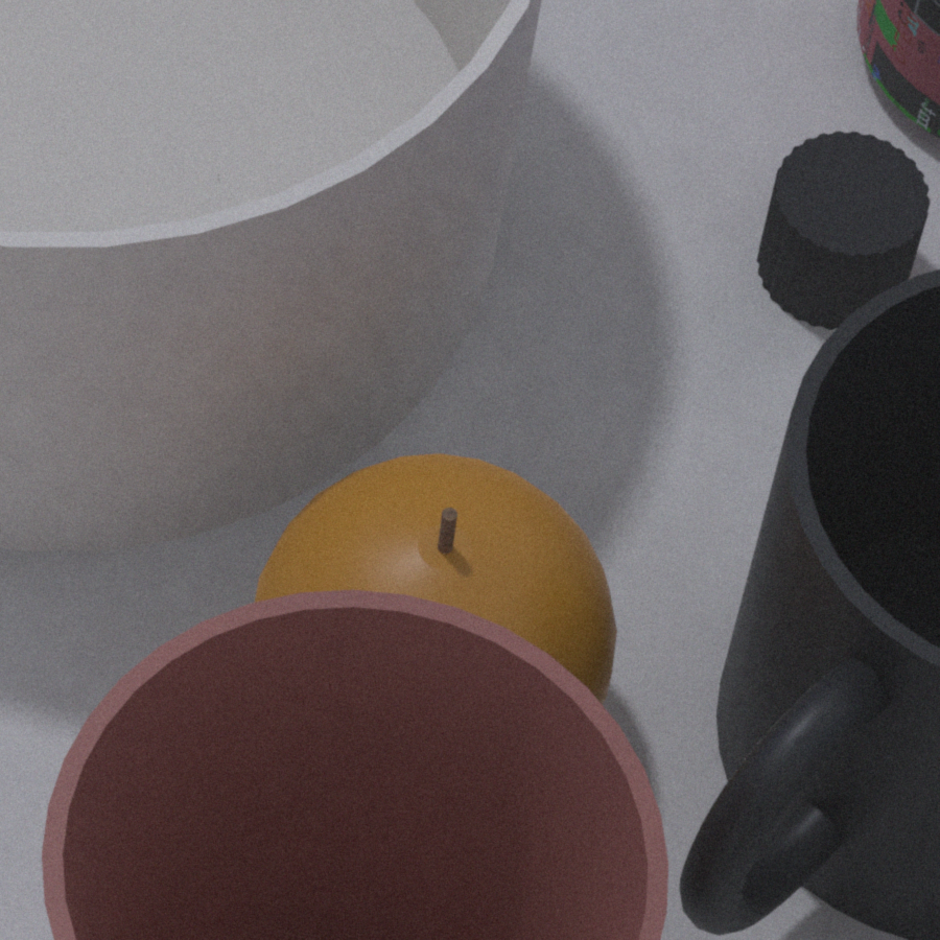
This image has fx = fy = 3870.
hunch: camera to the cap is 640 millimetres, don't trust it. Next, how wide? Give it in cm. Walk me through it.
Distance from the camera ≈ 70.9 cm
Endpoints: (768, 213), (917, 248)
Size in pixels = √((917 - 768)² + (248 - 213)²) = 153 px
True size = distance from the camera · size in pixels / focal length = 70.9 · 153 / 3870 = 2.8 cm
